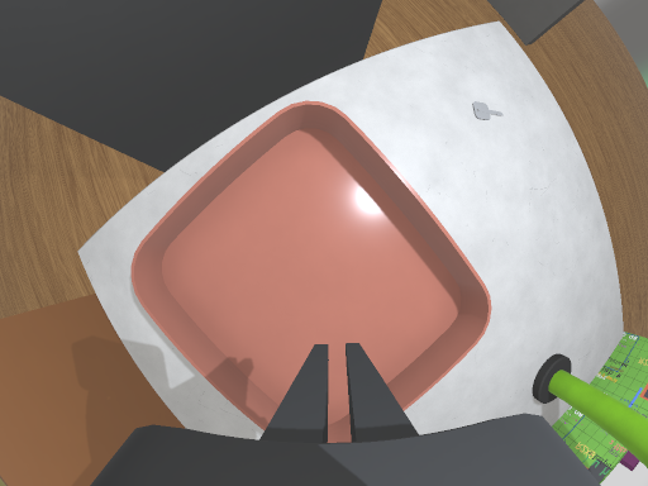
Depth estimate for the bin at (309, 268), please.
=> Roughly 30 cm.
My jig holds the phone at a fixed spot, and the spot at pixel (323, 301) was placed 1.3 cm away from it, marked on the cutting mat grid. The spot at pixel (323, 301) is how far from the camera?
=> I think there's been a mix-up: it looks like 30 cm, not 1.3 cm.
